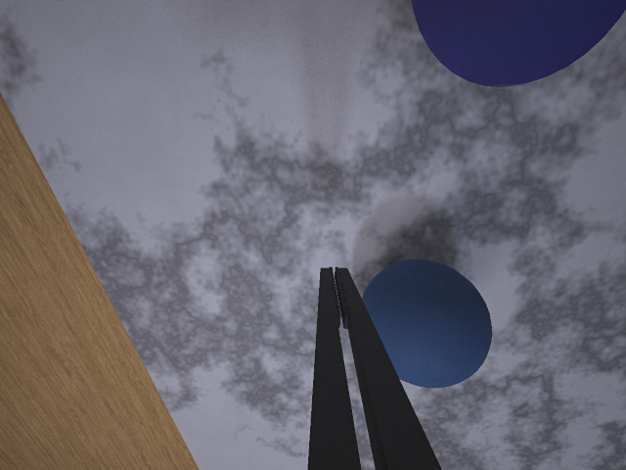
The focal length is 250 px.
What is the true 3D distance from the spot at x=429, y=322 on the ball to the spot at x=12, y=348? 147.4 cm.
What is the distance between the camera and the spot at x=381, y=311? 10.9 cm.
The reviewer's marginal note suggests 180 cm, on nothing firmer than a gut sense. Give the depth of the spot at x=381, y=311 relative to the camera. 10.9 cm.
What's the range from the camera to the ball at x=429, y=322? 9.8 cm.
